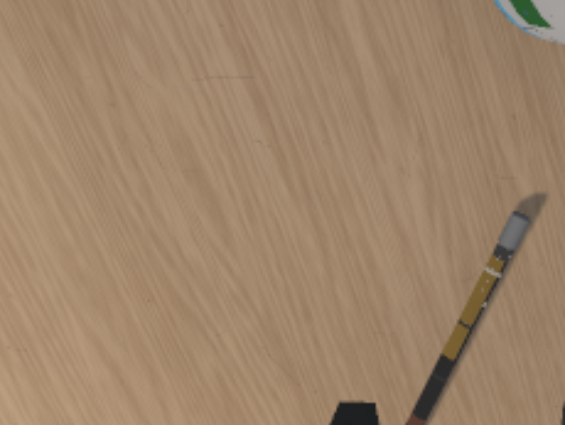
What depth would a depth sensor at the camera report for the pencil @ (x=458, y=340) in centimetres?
Roughly 28.7 cm.

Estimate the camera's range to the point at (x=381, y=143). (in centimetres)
Roughly 26.6 cm.

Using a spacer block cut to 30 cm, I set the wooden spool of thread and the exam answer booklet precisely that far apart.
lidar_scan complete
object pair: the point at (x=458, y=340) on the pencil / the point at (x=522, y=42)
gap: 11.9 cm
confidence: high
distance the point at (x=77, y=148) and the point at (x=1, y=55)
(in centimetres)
Roughly 4.3 cm.

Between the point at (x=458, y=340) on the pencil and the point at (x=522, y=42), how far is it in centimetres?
11.9 cm.

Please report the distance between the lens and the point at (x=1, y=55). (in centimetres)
Roughly 24.2 cm.

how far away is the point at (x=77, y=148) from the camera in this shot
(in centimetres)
Roughly 25.3 cm.

